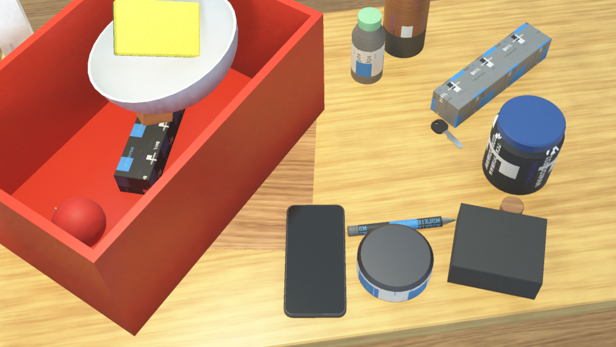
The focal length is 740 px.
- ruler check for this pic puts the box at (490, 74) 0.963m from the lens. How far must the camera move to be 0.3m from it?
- 0.663m
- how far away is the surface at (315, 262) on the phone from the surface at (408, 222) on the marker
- About 0.12m
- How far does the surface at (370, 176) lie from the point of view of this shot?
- About 0.923m
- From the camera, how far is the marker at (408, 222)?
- About 0.869m
